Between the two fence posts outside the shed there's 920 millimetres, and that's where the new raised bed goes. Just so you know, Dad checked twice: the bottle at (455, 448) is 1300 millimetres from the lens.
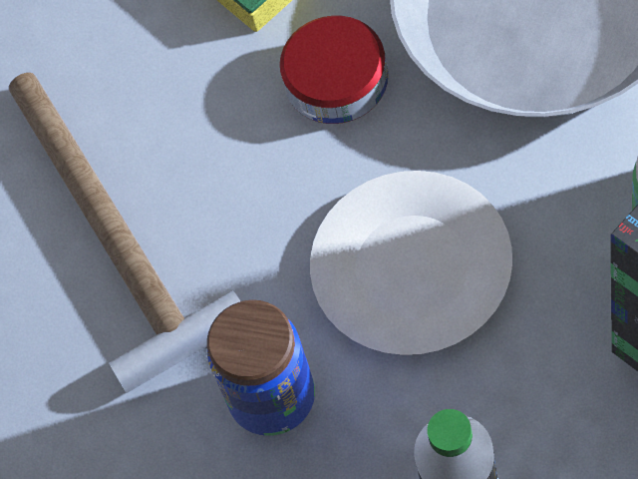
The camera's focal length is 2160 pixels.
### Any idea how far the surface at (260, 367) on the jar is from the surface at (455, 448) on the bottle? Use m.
about 0.14 m

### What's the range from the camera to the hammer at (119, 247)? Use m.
about 1.5 m

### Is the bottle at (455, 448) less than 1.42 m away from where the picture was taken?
yes

